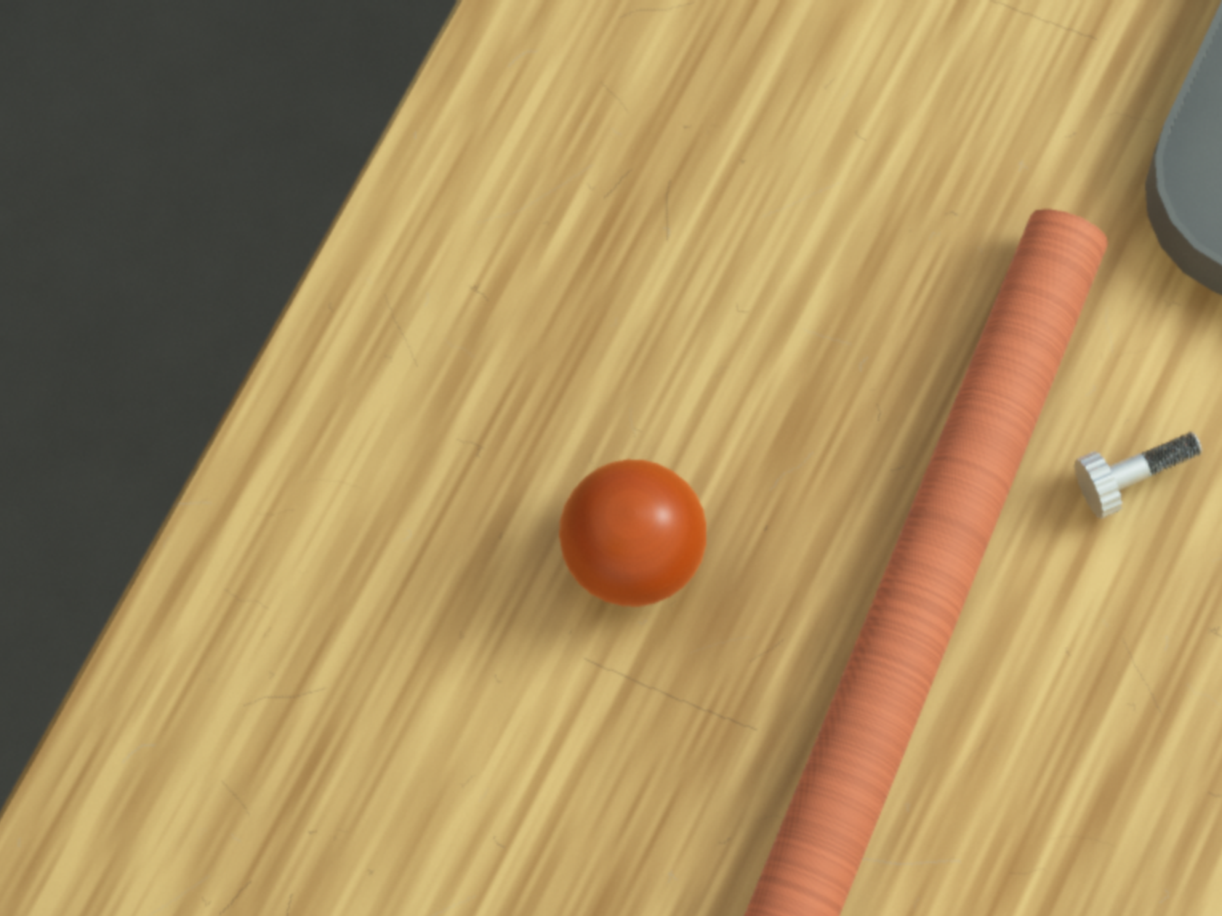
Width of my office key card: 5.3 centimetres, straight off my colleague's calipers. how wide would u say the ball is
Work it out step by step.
Depth ~ 81.0 cm
Opposite edges: (559, 533), (705, 533)
Size in pixels = 705 - 559 = 146 px
Focal length ~ 2840 px
True size = depth * size in pixels / focal length = 81.0 * 146 / 2840 = 4.2 cm
